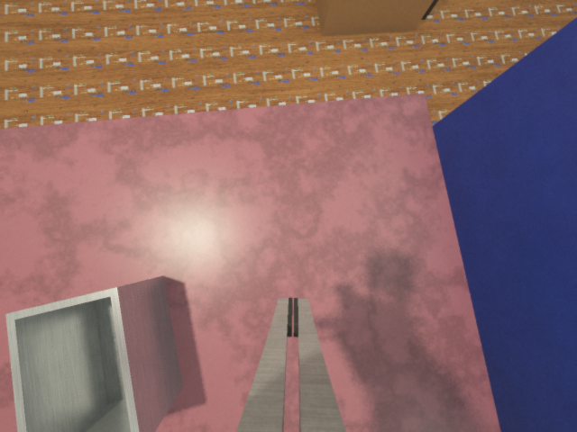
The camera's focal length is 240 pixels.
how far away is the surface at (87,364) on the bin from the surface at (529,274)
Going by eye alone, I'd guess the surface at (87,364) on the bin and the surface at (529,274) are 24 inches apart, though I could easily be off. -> around 21 inches
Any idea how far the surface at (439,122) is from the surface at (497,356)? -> around 17 inches
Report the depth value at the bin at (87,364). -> around 10 inches
